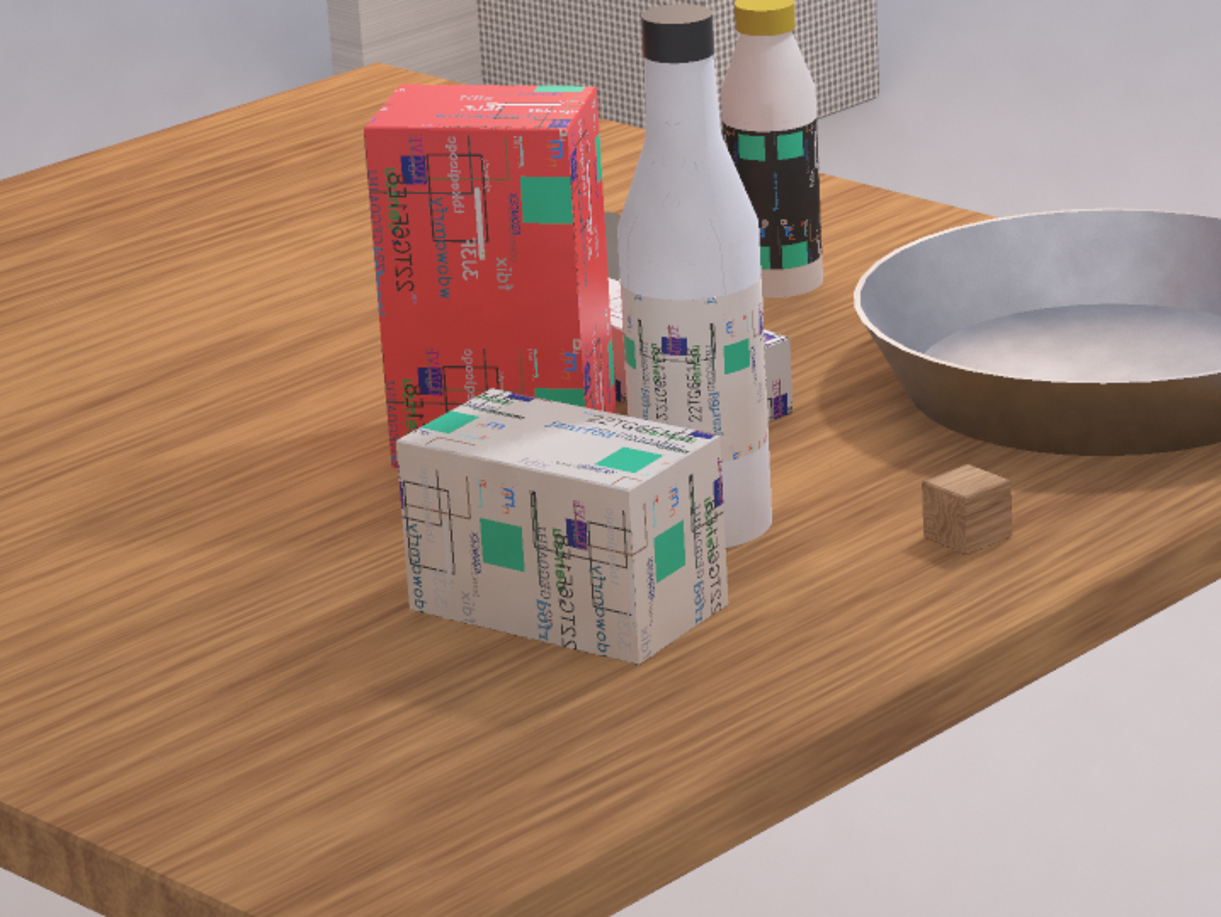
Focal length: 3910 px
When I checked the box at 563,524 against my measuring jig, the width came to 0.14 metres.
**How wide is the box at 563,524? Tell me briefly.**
0.14 metres, going by the figure you gave.

